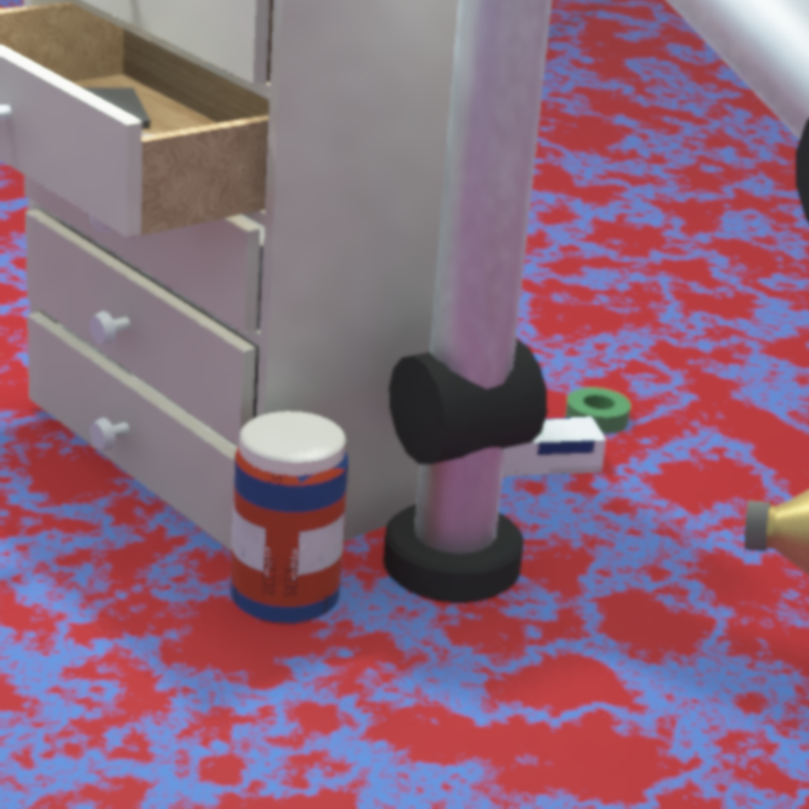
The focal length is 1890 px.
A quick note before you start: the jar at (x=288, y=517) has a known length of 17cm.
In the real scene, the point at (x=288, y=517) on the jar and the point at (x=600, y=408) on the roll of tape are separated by 52cm, point to point.
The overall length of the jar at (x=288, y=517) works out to 17cm.
